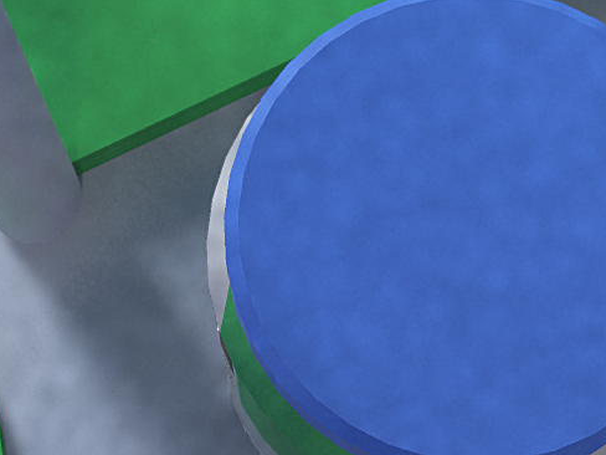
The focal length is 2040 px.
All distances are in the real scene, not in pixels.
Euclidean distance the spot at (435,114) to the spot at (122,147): 12 cm
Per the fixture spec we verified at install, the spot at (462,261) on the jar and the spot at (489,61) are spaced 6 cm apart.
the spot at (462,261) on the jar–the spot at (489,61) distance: 6 cm
